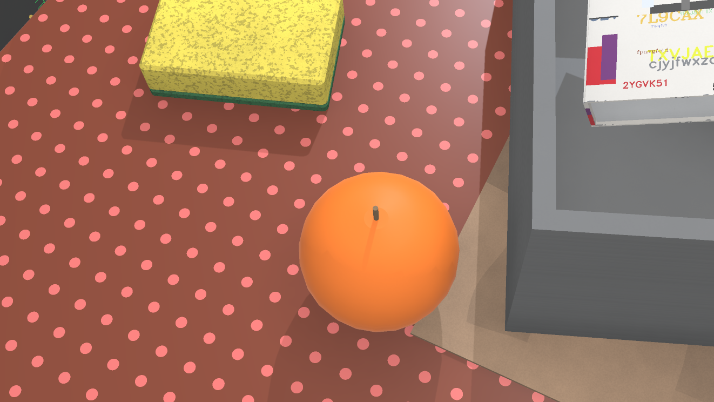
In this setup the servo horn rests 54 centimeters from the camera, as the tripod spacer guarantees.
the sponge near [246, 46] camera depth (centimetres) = 52.2
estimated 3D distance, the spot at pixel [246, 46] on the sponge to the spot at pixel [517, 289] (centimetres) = 21.9
